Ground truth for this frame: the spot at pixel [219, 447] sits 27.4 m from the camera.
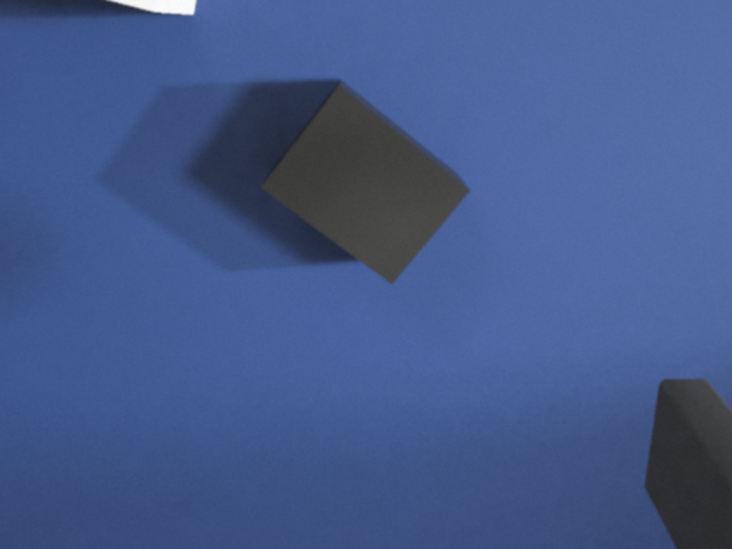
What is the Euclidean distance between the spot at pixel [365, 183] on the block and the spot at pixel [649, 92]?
Looks like 9.9 cm.
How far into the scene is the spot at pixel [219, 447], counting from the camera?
That 27.4 m doesn't fit this picture. I'd estimate 27.4 cm.
